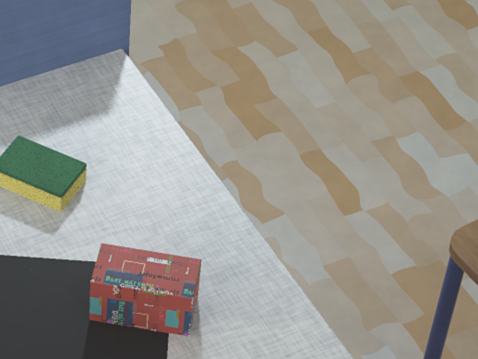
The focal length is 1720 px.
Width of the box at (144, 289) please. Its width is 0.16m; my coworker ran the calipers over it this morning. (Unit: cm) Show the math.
True size ≈ 16.0 cm, as given
So the width is 16.0 cm.
